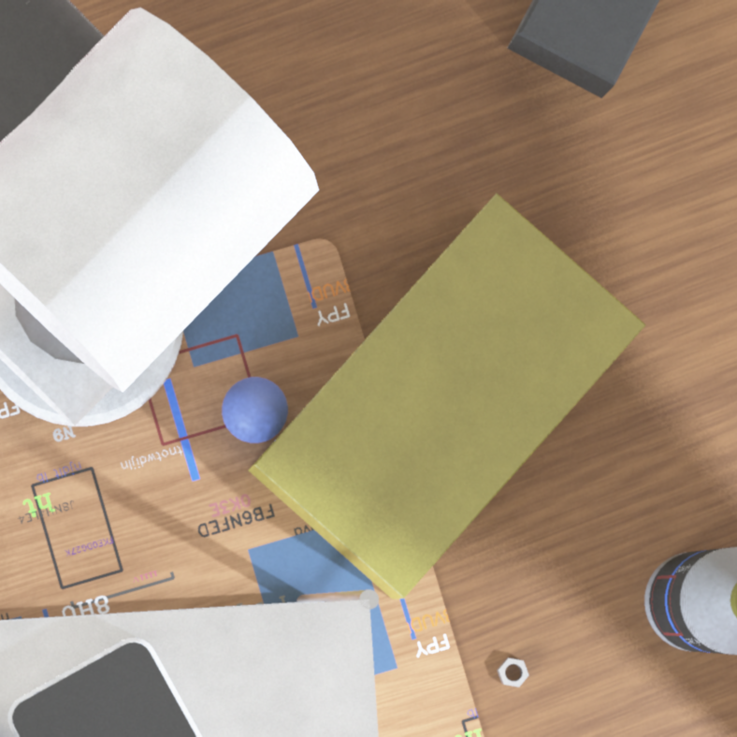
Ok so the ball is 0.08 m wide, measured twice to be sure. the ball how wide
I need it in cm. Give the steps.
True span = 8.0 cm (from the question)
So the width is 8.0 cm.
